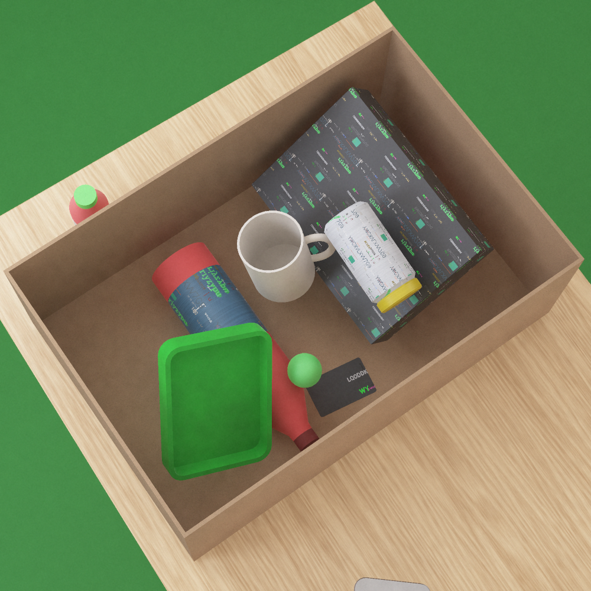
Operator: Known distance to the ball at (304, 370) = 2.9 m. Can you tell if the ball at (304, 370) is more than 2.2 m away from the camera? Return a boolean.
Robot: true
